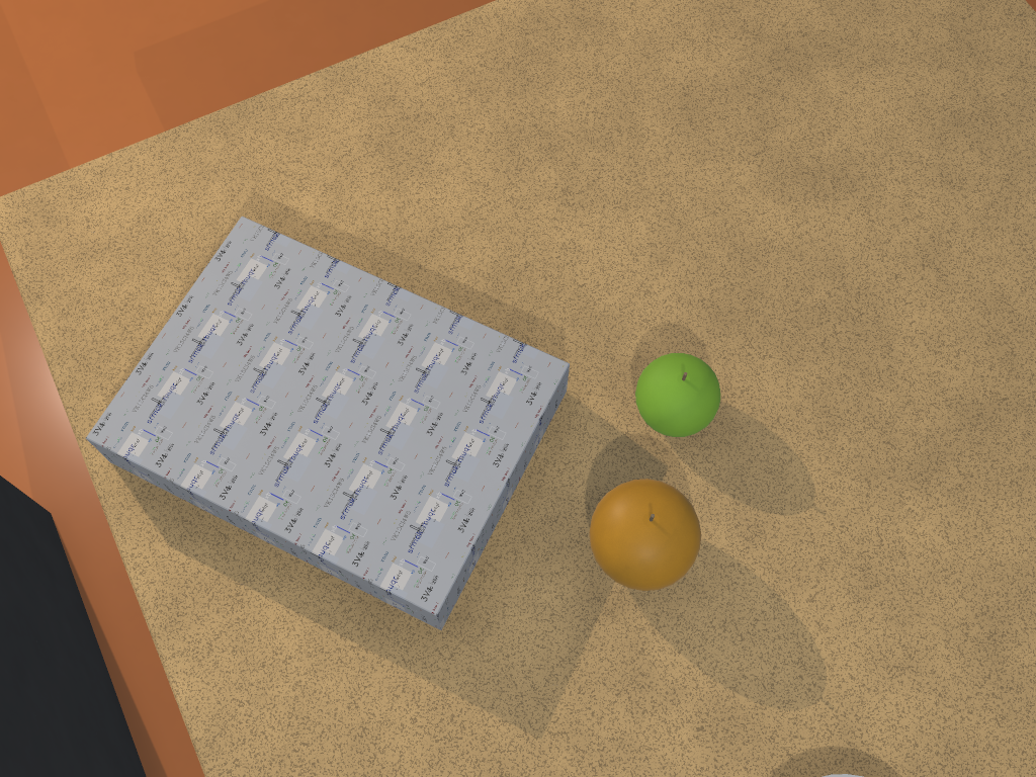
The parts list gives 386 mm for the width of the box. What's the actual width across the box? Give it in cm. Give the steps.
Real size ≈ 38.6 cm, as given
No estimate is needed, so the answer is 38.6 cm.
